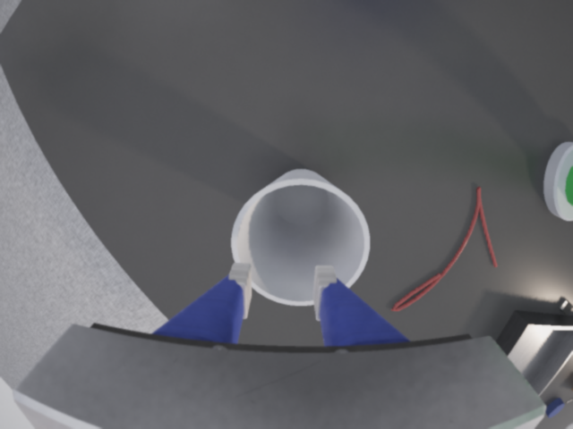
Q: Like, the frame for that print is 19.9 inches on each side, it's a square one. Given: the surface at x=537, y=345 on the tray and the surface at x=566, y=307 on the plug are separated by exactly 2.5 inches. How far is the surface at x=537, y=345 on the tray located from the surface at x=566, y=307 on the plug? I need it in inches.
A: 2.5 inches
